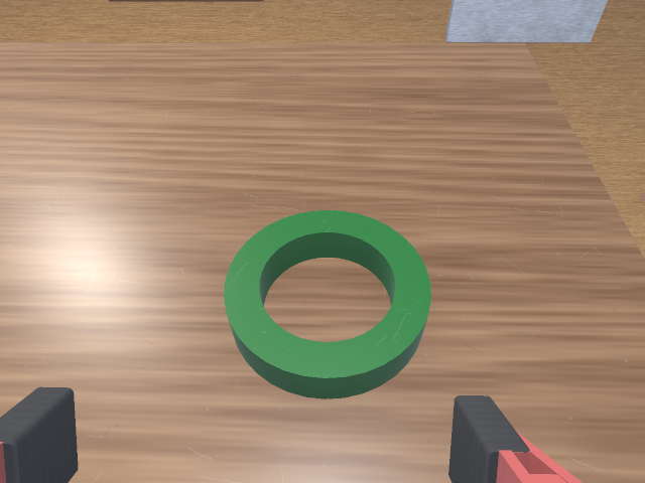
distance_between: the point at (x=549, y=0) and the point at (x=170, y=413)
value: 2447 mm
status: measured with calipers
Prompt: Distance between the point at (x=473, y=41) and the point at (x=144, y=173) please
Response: 2236 mm

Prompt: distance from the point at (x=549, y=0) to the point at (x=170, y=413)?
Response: 2447 mm

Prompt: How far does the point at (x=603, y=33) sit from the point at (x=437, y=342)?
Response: 2635 mm

